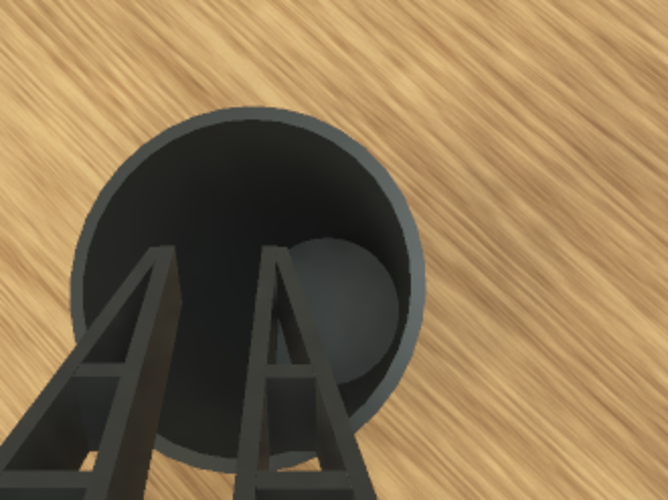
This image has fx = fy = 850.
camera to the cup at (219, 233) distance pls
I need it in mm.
238 millimetres

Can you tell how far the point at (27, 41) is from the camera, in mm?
313 millimetres

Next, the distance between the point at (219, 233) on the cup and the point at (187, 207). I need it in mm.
25 millimetres

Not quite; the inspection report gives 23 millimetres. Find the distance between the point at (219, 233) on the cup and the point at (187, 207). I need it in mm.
23 millimetres

